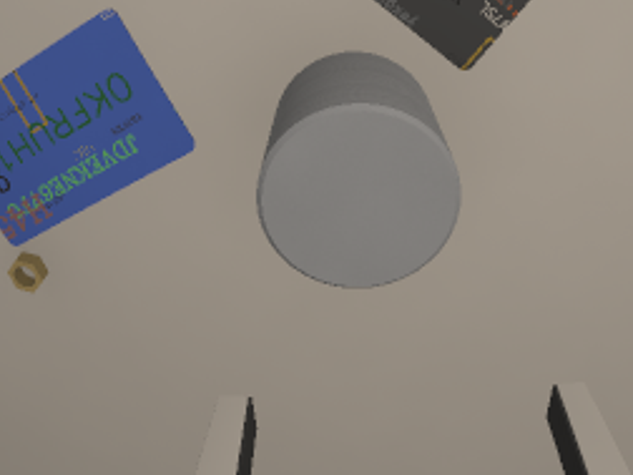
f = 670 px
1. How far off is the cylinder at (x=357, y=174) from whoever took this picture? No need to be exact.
Around 0.16 m
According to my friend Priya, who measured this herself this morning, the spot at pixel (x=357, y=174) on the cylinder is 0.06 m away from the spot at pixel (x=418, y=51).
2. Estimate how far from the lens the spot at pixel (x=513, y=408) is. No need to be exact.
Around 0.26 m
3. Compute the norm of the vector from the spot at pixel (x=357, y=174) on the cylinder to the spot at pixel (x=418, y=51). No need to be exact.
0.06 m
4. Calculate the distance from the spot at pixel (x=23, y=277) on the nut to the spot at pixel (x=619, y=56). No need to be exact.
Around 0.22 m
